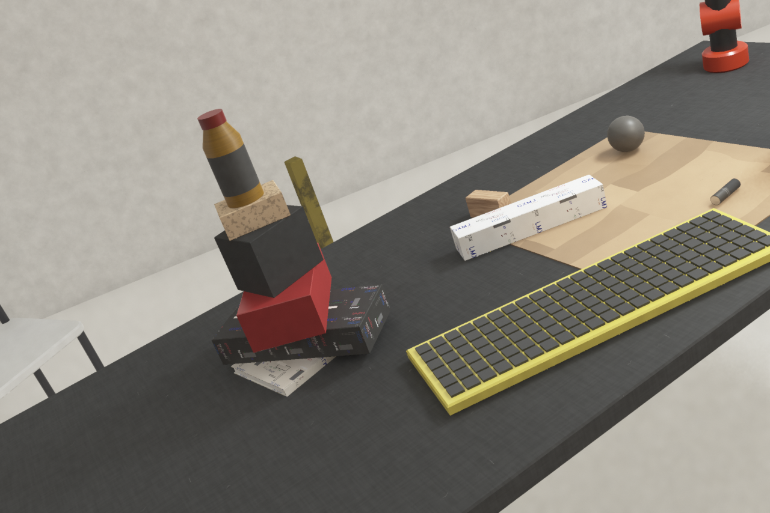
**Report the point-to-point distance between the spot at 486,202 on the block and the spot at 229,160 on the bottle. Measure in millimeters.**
around 432 mm

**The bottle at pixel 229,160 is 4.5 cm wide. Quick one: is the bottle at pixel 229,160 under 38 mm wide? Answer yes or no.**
no

